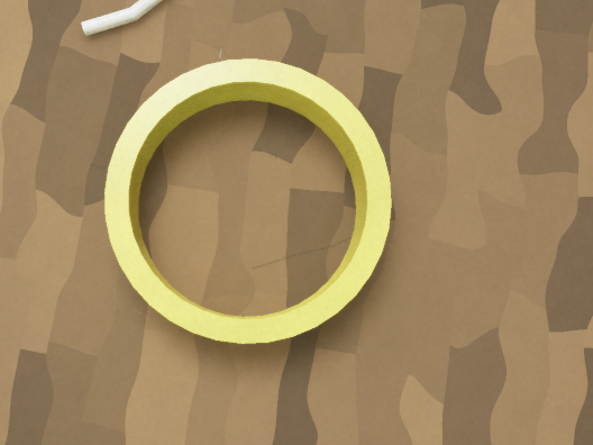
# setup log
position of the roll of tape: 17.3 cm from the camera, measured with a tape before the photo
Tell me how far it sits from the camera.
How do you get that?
Depth ≈ 17.3 cm (from the question)
There's nothing to calculate: the depth is 17.3 cm.
